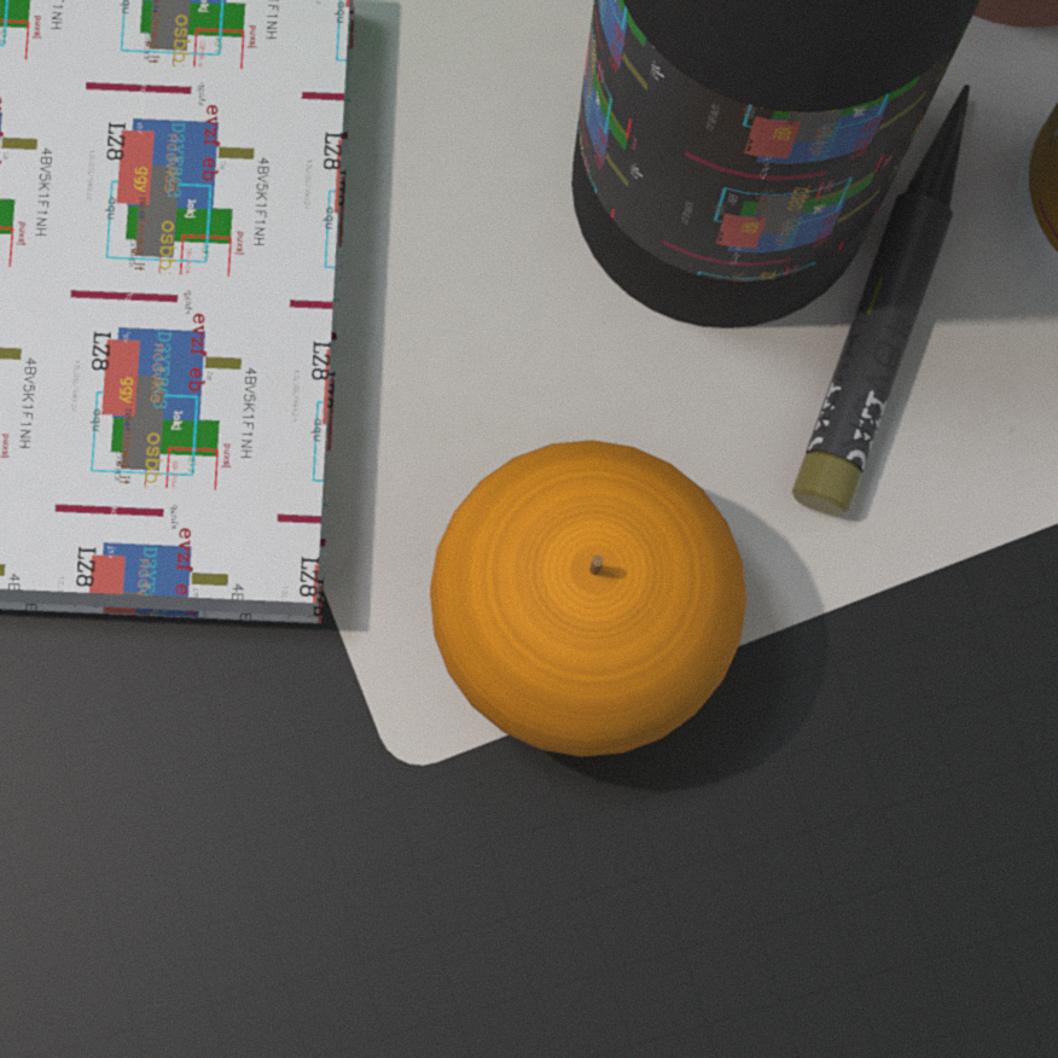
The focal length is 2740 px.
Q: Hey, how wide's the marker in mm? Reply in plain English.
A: Just about 14 millimetres.
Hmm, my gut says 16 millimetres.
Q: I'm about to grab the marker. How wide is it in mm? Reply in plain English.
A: That'd be about 14 millimetres.
